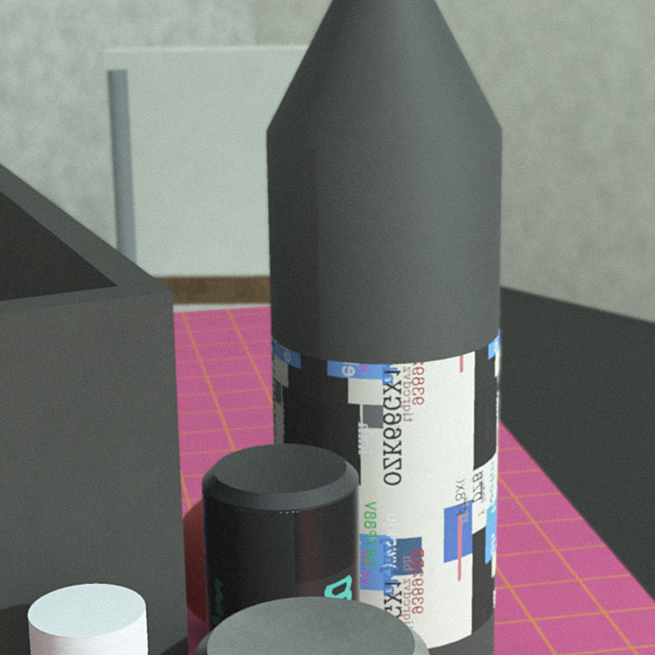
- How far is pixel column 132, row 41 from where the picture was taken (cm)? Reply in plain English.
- Maybe 443.7 cm.
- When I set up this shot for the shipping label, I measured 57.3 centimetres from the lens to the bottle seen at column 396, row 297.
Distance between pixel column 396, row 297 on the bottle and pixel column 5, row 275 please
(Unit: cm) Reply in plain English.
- It comes to 14 cm.
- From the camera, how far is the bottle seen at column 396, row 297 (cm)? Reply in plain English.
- 57.3 cm, as you mentioned.
